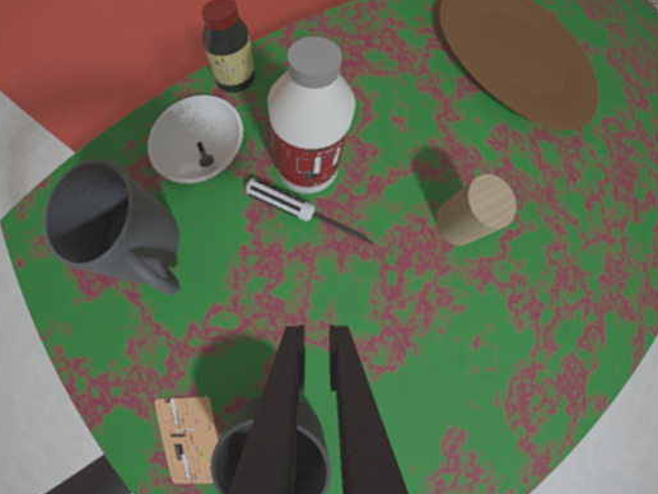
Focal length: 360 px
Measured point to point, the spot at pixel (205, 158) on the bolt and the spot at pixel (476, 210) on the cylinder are 0.236m apart.
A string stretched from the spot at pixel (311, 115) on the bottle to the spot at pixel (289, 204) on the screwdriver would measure 0.11m.
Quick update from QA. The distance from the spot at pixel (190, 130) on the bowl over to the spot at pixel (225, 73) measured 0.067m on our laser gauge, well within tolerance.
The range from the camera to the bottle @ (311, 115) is 0.207m.
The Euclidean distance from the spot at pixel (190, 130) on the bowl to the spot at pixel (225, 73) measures 0.067m.
